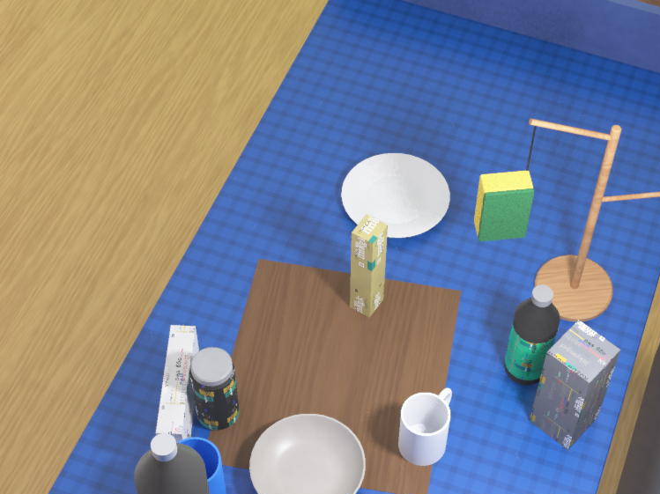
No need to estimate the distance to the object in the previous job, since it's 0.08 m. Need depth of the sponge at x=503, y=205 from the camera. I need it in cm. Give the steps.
True size ≈ 7.7 cm
Edge pixels: (476, 206), (530, 206)
Size in the image = 530 − 476 = 54 px
Focal length ≈ 1300 px
Distance from the camera = focal length × true size / size in the image = 1300 × 7.7 / 54 = 185.4 cm
